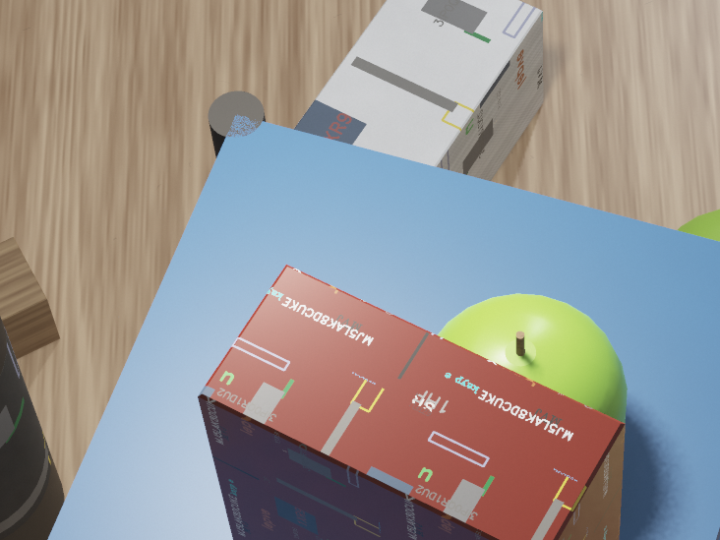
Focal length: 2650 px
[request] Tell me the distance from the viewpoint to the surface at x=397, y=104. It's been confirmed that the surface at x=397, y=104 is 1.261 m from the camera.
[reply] Based on your figure, 1.261 m.
